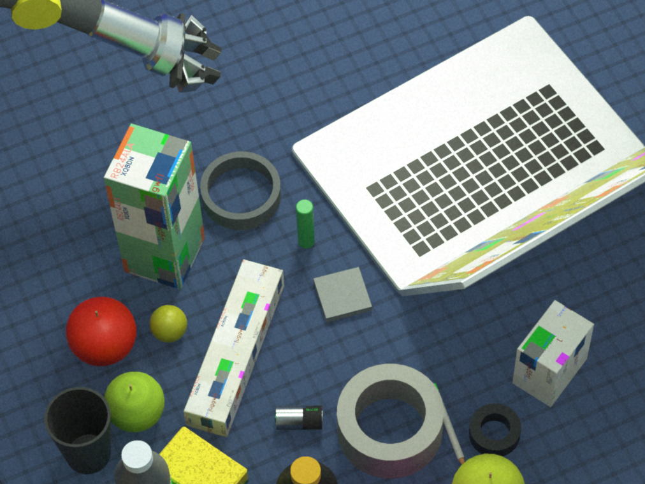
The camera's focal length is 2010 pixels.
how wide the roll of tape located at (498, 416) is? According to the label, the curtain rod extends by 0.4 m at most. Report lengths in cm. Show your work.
Distance: about 217.6 cm
Edges: (470, 426), (520, 432)
Size in the image = sqrt((520 - 470)^2 + (432 - 426)^2) = 50 px
True size = distance * size in the image / focal length = 217.6 * 50 / 2010 = 5.4 cm
